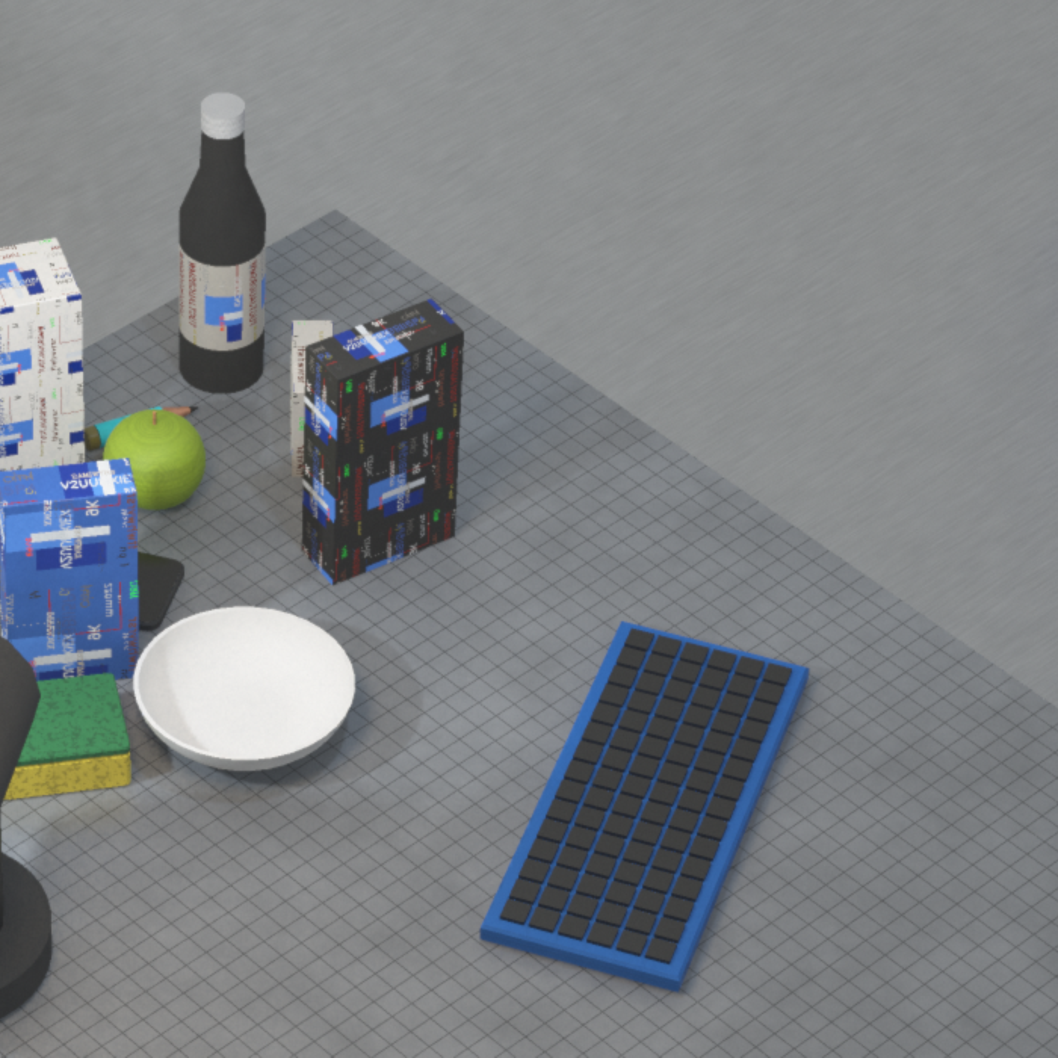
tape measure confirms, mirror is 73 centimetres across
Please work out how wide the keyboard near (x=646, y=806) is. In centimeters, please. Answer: approximately 13 centimetres
